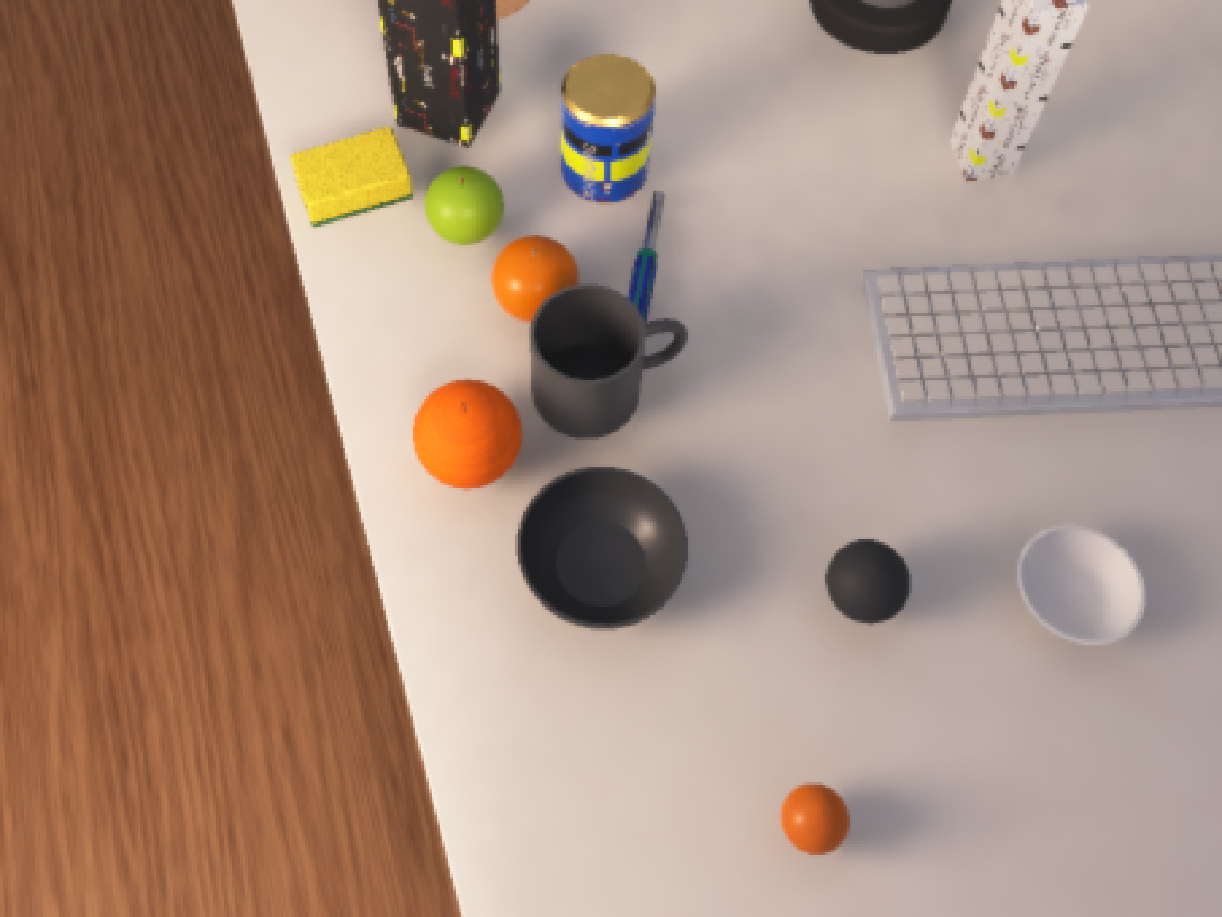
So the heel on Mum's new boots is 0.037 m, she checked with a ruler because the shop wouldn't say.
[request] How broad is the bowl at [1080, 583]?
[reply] 0.08 m
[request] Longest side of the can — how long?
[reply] 0.12 m
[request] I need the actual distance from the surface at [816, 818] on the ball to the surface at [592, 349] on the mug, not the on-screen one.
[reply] 0.38 m
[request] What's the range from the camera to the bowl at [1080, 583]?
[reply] 0.98 m
